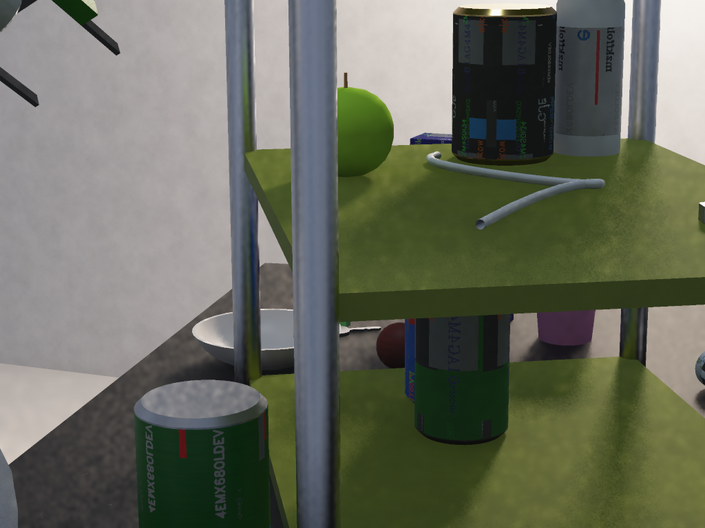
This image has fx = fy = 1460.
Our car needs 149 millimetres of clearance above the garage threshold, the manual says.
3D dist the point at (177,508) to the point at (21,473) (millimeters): 249
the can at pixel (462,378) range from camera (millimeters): 988
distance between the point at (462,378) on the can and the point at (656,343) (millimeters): 355
